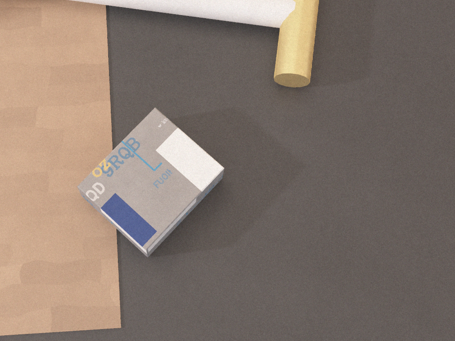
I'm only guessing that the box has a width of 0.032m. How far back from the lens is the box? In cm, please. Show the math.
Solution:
True size ≈ 8.2 cm
Endpoints: (110, 223), (190, 138)
Size in pixels = √((190 − 110)² + (223 − 138)²) = 117 px
Focal length ≈ 810 px
Distance from the camera = focal length × true size / size in pixels = 810 × 8.2 / 117 = 56.8 cm
